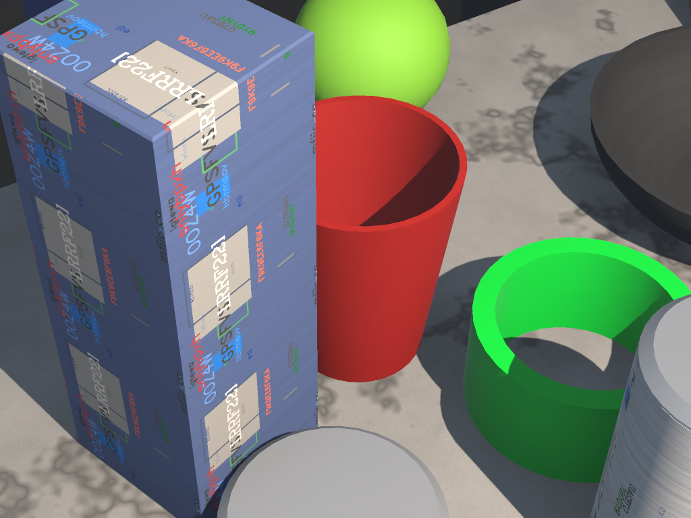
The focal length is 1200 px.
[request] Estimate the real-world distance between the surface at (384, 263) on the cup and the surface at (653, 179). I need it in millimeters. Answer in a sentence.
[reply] Measured in 3D, the distance from the surface at (384, 263) on the cup to the surface at (653, 179) is 215 mm.
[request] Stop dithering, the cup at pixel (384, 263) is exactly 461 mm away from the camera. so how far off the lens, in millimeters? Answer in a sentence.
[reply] In camera coordinates, the cup at pixel (384, 263) has a depth of 461 mm.
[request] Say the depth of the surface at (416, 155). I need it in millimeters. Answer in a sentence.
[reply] The range from the camera to the surface at (416, 155) is 508 mm.
